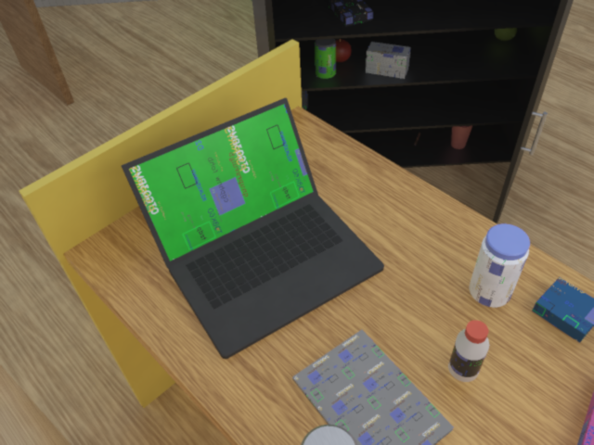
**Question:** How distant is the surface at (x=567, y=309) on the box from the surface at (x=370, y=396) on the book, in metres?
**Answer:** Looks like 0.347 meters.

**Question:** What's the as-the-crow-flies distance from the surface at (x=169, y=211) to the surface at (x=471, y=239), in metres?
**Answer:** That's roughly 0.543 meters.

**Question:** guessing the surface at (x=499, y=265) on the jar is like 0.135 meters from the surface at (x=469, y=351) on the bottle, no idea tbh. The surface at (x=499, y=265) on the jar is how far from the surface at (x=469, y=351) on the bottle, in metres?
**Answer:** Roughly 0.145 meters.

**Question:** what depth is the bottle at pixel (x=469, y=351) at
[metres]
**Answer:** Looks like 0.811 meters.

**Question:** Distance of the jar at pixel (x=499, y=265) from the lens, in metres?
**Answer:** Looks like 0.87 meters.

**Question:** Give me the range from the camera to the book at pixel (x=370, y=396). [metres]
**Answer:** Roughly 0.851 meters from the viewpoint.

